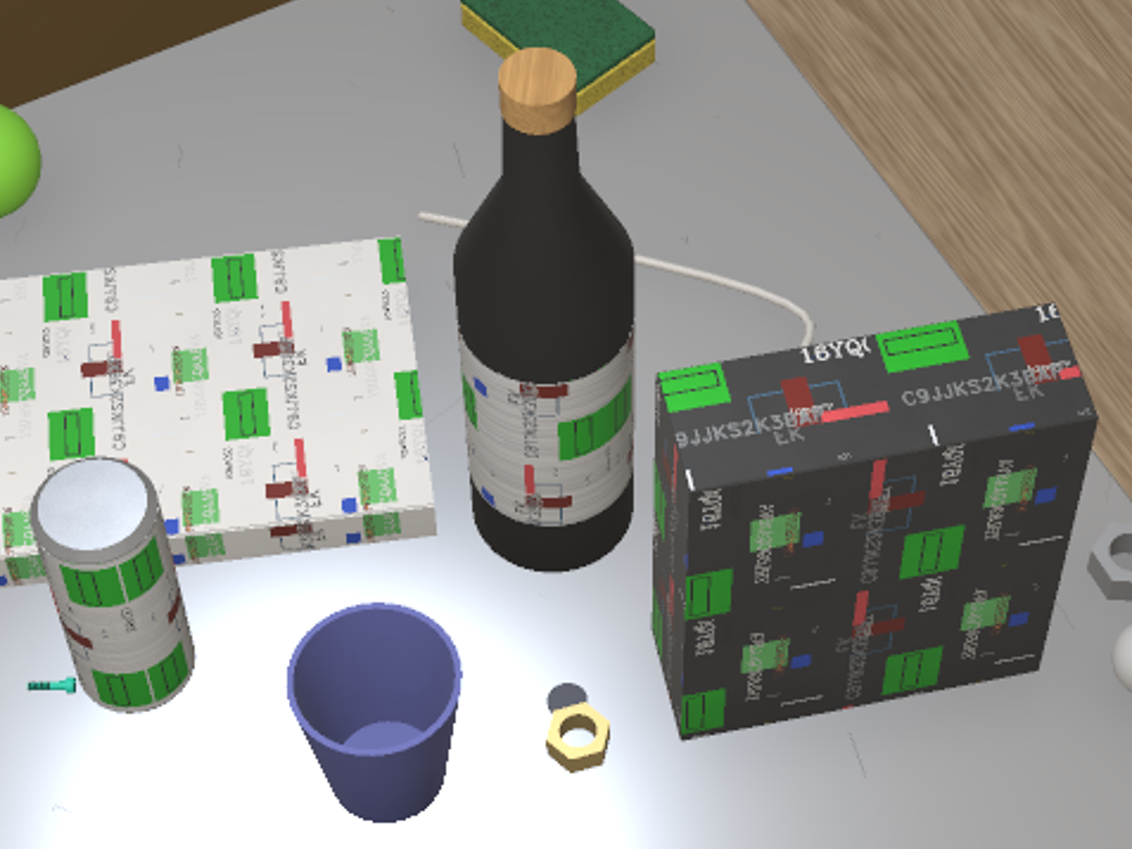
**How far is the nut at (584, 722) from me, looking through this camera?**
Approx. 1285 millimetres.

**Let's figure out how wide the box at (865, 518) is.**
Approx. 187 millimetres.

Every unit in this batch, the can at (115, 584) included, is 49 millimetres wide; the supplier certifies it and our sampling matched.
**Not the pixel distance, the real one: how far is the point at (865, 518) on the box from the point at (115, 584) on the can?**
Approx. 306 millimetres.

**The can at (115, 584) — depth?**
Approx. 1173 millimetres.

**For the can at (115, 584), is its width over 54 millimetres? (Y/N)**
N.

